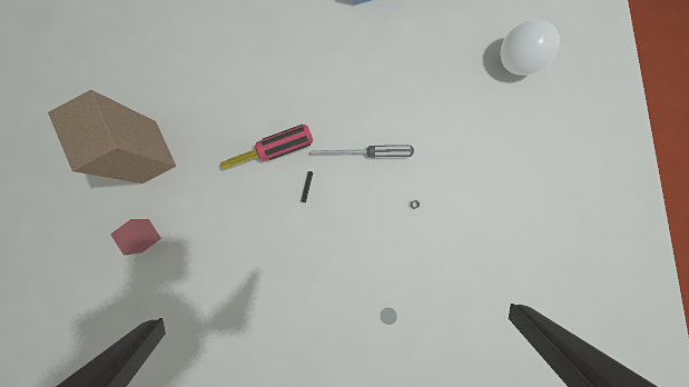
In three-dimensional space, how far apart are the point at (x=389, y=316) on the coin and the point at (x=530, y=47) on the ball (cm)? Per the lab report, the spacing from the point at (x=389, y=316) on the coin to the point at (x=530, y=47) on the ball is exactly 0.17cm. 0.17cm can't be right. It looks like about 33.1cm.
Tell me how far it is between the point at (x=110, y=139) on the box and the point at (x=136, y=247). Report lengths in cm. 13.1cm.
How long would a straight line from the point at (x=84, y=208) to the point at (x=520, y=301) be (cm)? 54.5cm.
